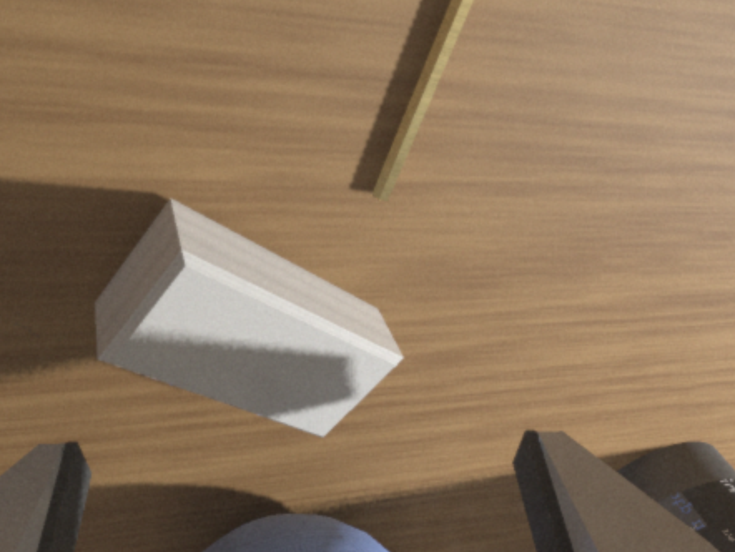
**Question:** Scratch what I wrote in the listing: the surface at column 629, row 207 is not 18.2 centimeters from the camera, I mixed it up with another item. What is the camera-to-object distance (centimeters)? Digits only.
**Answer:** 14.5

